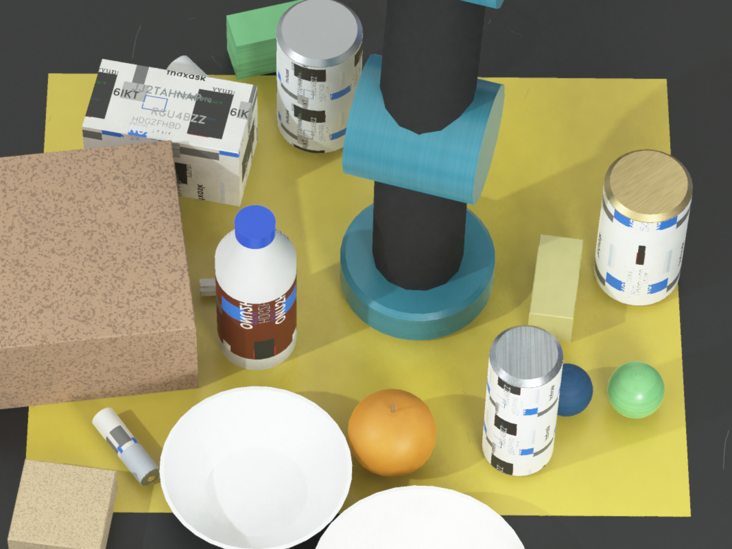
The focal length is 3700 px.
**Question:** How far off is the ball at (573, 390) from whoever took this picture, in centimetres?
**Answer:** 274

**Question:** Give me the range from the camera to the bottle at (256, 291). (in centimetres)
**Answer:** 270

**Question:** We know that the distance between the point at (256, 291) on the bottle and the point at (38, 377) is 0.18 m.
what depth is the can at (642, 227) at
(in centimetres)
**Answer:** 276

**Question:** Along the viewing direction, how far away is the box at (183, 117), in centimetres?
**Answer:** 285

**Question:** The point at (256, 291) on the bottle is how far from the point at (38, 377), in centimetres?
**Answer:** 18

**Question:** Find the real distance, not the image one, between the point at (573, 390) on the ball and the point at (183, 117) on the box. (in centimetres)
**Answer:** 37

